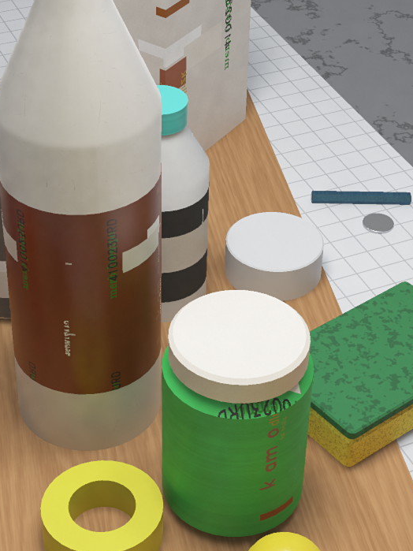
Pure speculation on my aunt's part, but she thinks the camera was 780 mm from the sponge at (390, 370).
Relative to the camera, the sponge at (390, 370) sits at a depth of 693 mm.
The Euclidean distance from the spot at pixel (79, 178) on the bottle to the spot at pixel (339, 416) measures 190 mm.
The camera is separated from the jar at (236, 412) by 583 mm.
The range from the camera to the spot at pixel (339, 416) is 666 mm.
